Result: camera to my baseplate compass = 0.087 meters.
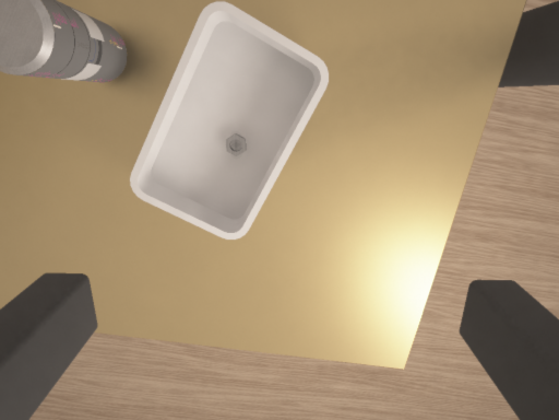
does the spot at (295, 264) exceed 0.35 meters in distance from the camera yes
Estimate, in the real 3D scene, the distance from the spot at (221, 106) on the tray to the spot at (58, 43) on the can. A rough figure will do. around 0.15 meters
